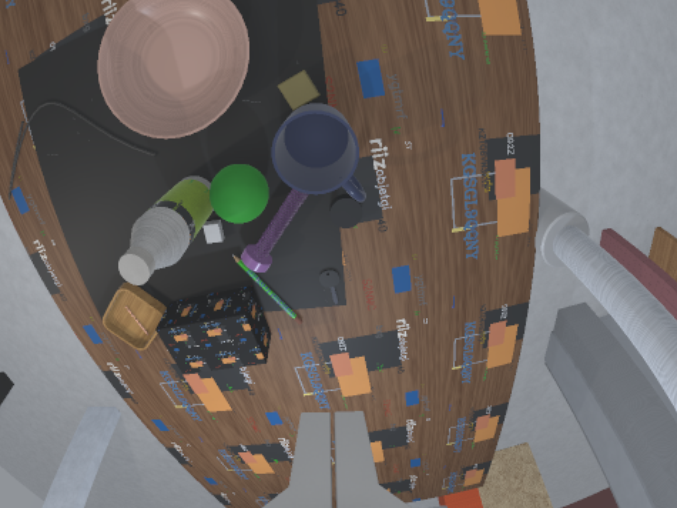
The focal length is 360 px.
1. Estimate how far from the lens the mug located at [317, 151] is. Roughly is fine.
The distance from the camera to the mug located at [317, 151] is 40 cm.
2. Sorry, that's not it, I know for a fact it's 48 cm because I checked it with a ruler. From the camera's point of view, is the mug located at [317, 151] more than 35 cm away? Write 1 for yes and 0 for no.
1
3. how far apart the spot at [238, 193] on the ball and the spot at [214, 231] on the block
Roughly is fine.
The distance from the spot at [238, 193] on the ball to the spot at [214, 231] on the block is 12 cm.
